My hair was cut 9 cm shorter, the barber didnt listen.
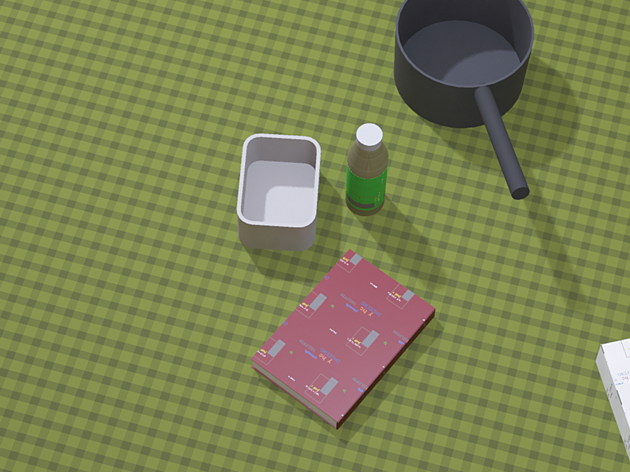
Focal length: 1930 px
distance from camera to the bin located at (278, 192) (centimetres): 235
